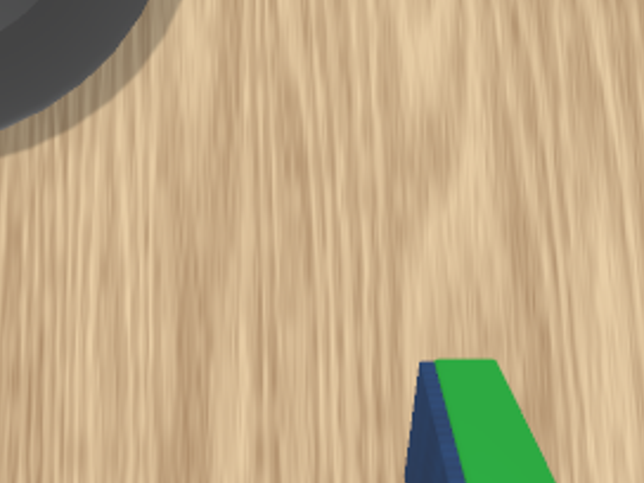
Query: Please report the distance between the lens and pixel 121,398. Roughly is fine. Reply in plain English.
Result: Roughly 30 centimeters from the viewpoint.
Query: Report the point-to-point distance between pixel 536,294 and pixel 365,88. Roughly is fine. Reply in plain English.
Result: Estimated: 8 centimeters.
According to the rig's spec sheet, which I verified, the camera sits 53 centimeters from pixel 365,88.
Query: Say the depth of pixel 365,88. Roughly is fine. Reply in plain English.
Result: That's 53 centimeters.
